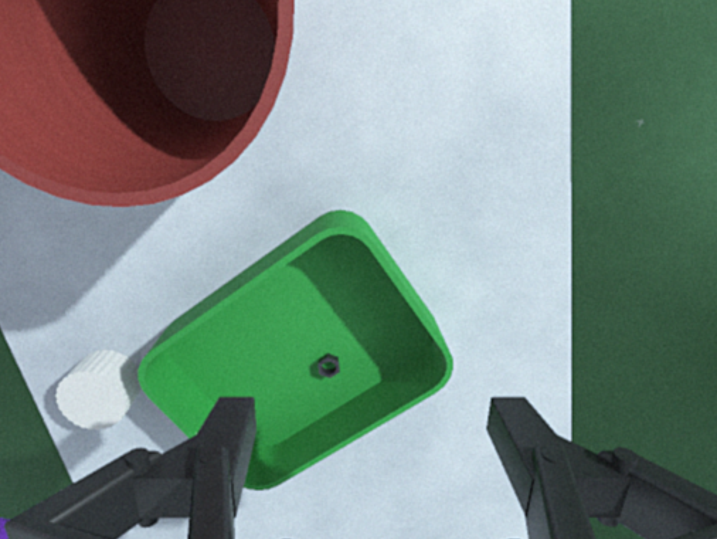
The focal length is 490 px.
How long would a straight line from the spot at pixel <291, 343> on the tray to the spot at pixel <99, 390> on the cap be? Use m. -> 0.086 m.
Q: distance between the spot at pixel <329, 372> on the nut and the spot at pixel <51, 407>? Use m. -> 0.14 m.
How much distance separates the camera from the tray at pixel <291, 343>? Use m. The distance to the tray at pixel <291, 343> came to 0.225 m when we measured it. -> 0.225 m.
